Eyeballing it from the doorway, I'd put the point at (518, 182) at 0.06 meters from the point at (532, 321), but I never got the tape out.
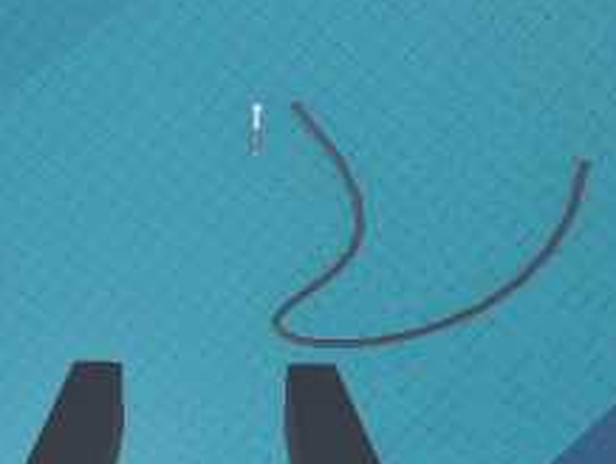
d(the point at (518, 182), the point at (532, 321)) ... 0.075 meters
